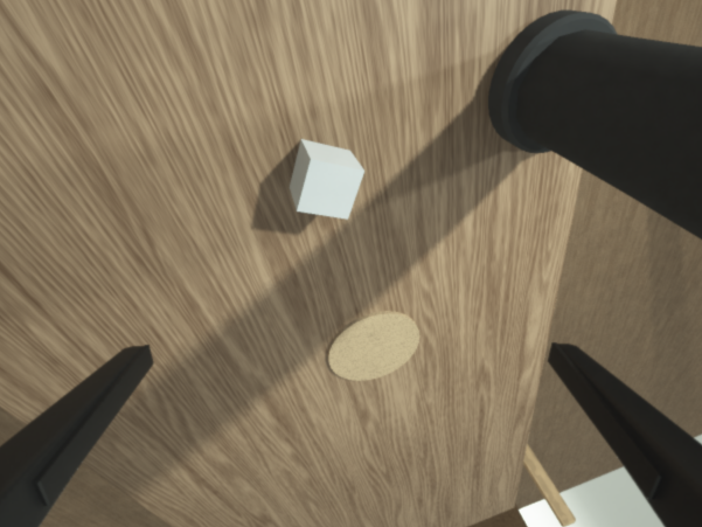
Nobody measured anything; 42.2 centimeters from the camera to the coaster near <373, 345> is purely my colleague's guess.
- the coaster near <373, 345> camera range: 39.2 centimeters.
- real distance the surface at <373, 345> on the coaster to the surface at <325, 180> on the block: 20.6 centimeters.
